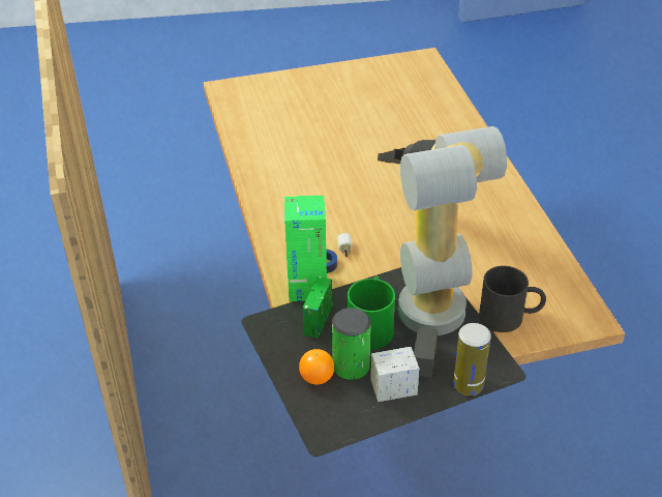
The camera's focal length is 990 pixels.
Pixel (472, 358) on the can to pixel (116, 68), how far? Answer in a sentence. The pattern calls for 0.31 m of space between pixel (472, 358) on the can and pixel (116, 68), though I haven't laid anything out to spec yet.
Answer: As the crow flies, pixel (472, 358) on the can to pixel (116, 68) is 2.47 m.
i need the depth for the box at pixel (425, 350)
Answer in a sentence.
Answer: Relative to the camera, the box at pixel (425, 350) sits at a depth of 1.74 m.
